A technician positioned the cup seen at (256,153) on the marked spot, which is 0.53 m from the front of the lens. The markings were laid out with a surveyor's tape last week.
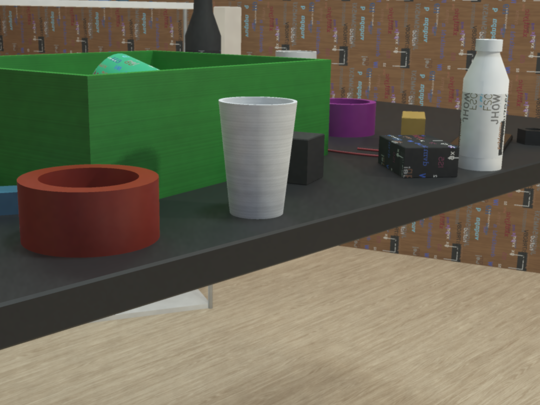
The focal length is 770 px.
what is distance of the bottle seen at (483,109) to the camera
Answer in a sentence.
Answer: That's 0.722 m.
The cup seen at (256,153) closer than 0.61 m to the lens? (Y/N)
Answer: Y
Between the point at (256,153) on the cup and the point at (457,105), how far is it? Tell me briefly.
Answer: 2.11 m
